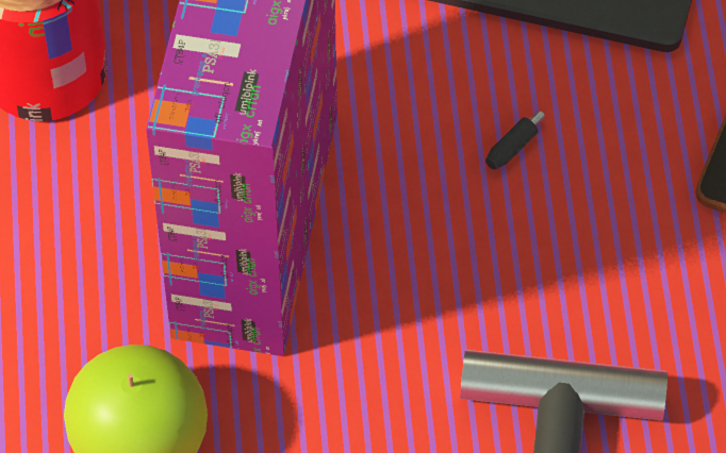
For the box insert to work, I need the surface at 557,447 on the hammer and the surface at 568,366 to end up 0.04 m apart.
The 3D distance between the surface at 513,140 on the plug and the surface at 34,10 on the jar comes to 0.28 m.
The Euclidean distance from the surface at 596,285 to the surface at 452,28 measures 0.19 m.
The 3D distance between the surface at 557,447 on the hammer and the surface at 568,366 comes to 0.05 m.
